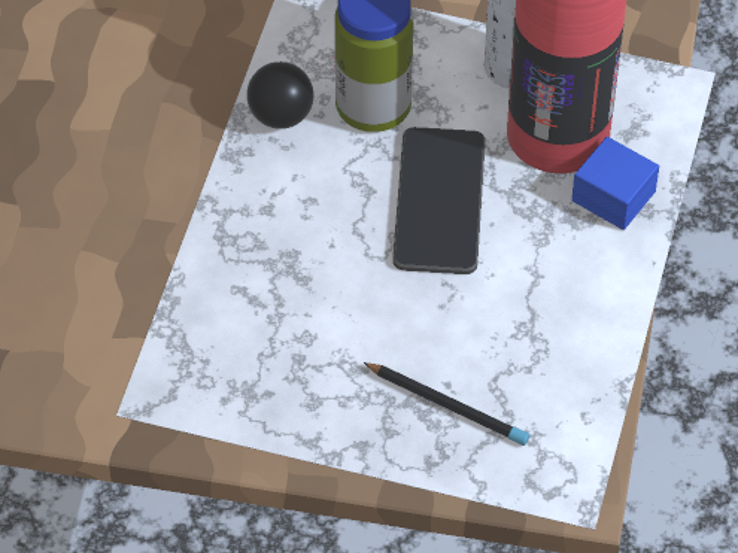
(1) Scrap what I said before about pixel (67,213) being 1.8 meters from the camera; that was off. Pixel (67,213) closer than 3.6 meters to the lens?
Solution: yes
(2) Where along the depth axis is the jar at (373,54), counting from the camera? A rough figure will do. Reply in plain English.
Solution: 2.3 meters.
